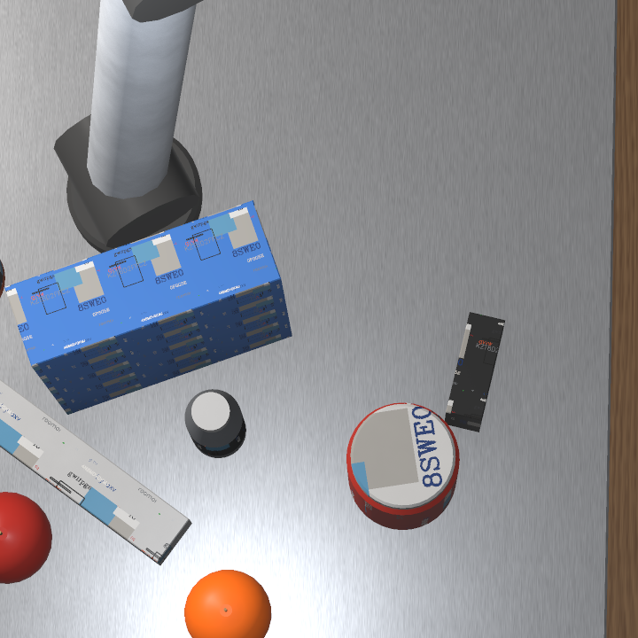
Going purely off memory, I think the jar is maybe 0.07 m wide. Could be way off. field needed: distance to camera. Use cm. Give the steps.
Physical size ~ 8.5 cm
Opposite edges: (346, 466), (458, 466)
Size in the image = 458 - 346 = 112 px
Focal length ~ 3160 px
Distance from the camera = focal length * physical size / size in the image = 3160 * 8.5 / 112 = 239.8 cm
